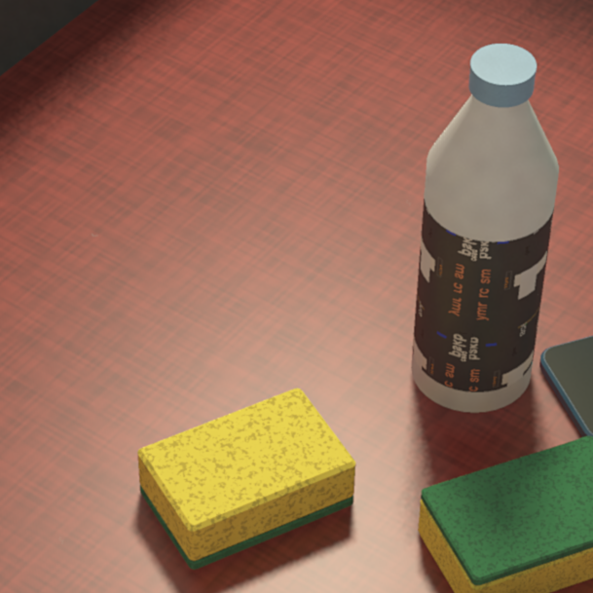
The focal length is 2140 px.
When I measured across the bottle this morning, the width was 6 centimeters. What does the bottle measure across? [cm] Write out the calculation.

Actual size ~ 6.0 cm (your figure)
Answer: 6.0 cm
